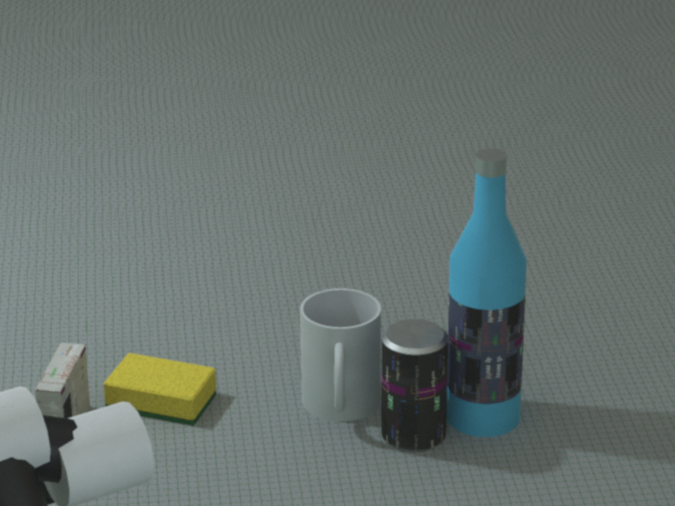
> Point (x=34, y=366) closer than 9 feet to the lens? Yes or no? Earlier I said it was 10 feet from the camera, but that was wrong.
yes
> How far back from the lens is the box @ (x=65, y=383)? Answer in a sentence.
I'd estimate 7 feet.
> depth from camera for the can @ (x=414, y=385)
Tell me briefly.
7 feet from the camera.
